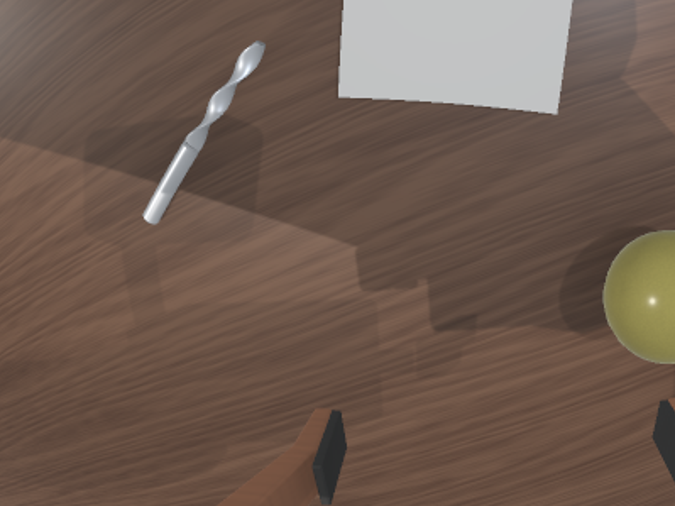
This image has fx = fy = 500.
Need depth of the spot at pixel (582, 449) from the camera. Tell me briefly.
It's about 25 centimeters away.
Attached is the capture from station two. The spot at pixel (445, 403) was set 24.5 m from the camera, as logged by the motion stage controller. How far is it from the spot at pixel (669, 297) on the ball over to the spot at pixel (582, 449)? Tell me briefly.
Roughly 14.1 centimeters.
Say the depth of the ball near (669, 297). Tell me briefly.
Its depth is about 15.2 centimeters.
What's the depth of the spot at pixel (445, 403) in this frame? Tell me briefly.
That 24.5 m doesn't fit this picture. I'd estimate 24.5 centimeters.
